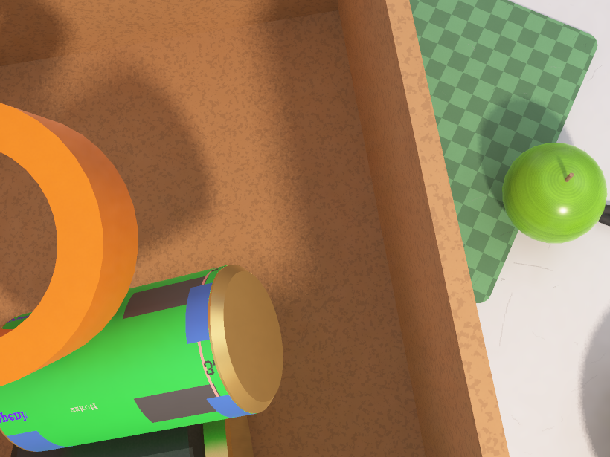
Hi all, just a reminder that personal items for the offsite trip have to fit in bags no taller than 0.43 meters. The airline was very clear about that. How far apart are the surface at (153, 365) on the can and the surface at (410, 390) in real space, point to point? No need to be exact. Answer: 0.2 meters
